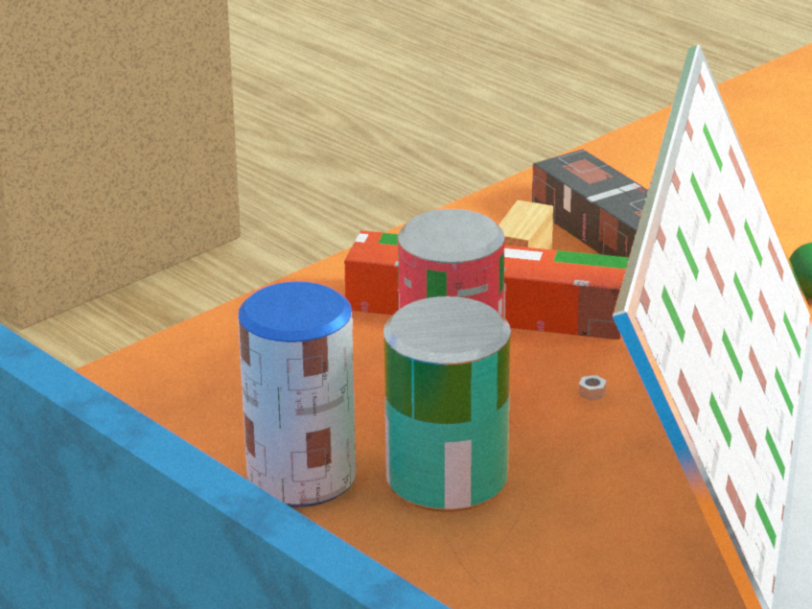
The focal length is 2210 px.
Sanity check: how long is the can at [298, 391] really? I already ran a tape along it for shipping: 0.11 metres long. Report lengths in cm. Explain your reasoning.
Real span = 11.0 cm (given)
Answer: 11.0 cm
